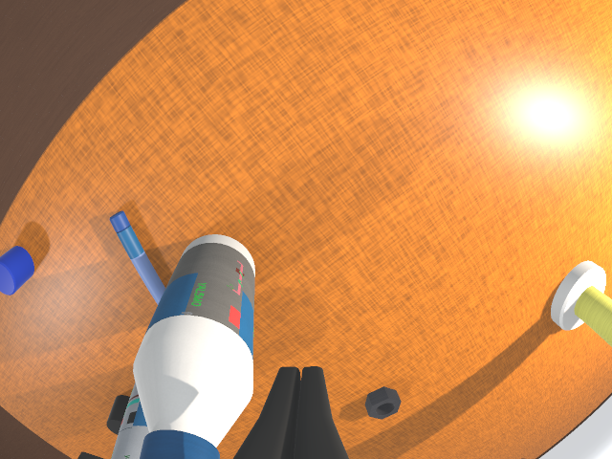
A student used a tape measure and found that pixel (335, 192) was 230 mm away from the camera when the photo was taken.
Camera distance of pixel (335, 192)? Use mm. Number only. 230
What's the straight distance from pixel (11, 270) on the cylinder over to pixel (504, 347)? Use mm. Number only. 491
